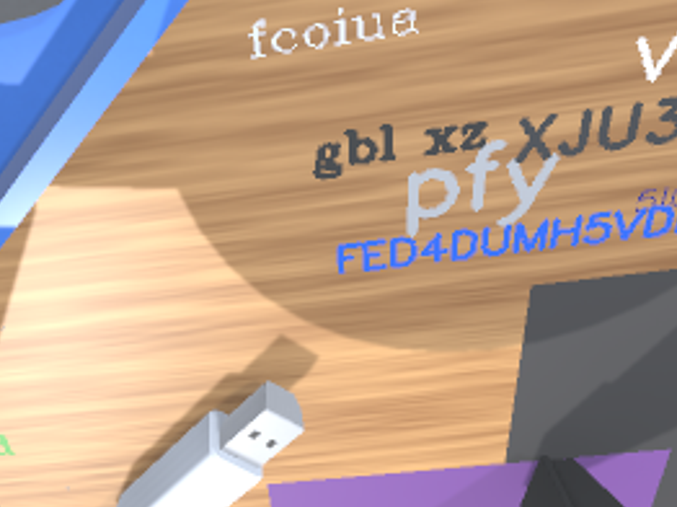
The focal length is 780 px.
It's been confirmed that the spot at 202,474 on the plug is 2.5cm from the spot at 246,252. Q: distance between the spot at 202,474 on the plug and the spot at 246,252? 2.5cm.
